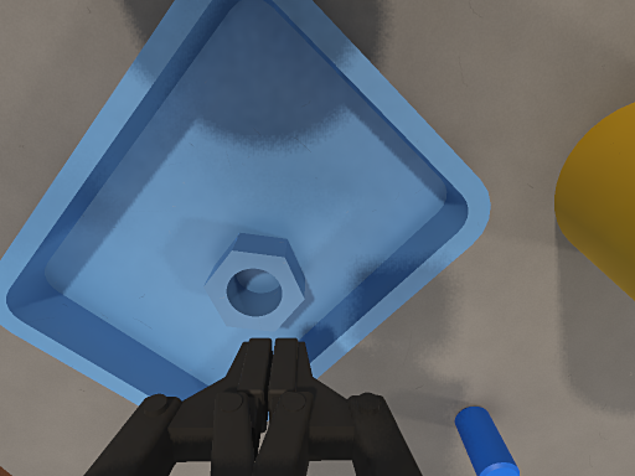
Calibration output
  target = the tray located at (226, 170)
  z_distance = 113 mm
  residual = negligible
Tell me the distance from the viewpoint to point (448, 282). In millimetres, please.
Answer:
132
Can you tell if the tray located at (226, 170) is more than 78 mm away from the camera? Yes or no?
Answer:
Yes
